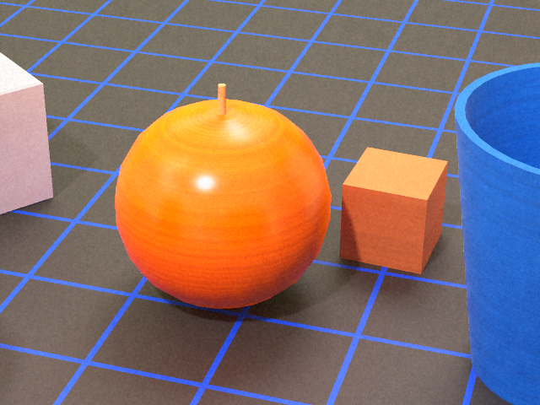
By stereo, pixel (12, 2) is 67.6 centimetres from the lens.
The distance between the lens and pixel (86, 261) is 45.1 centimetres.
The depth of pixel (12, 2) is 67.6 centimetres.
